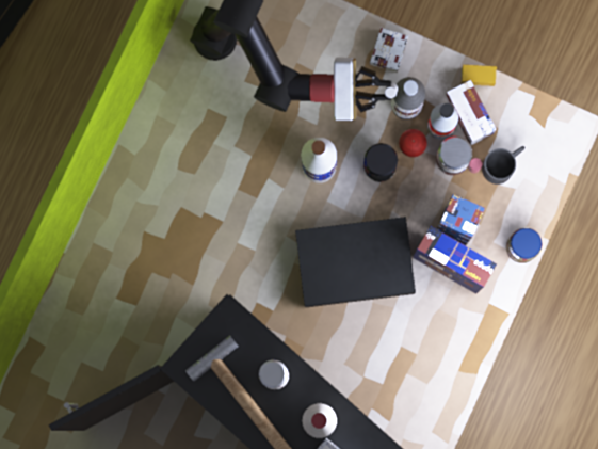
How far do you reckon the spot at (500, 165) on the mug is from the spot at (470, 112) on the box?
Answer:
15 cm
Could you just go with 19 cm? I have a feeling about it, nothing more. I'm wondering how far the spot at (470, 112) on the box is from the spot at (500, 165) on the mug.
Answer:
15 cm
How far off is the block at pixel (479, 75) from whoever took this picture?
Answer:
436 cm
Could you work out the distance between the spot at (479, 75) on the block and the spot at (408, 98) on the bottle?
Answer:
23 cm
